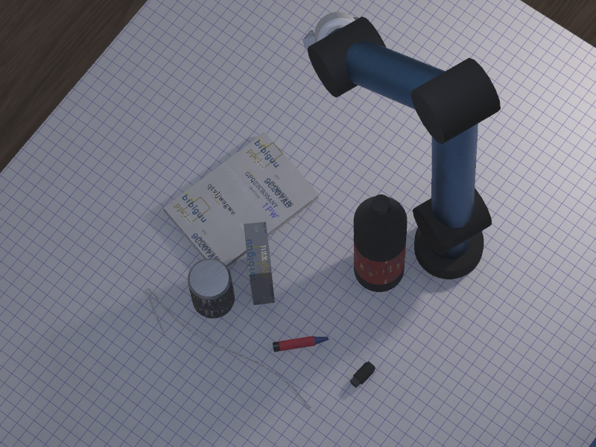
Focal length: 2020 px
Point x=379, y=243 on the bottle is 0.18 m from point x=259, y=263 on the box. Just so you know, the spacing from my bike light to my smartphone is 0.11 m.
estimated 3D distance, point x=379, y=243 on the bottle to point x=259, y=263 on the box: 0.18 m.
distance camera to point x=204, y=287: 2.86 m.
